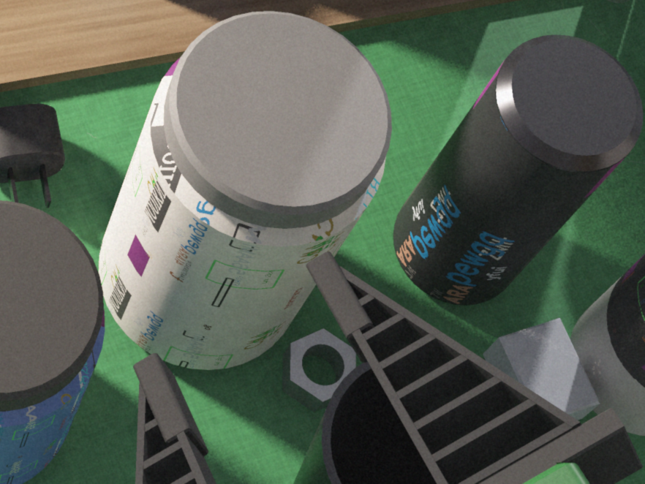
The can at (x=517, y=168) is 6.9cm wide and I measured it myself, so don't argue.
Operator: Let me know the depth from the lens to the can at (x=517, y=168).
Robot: 84.6cm.
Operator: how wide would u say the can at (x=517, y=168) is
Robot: 6.9cm.
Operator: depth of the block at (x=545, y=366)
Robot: 94.8cm.
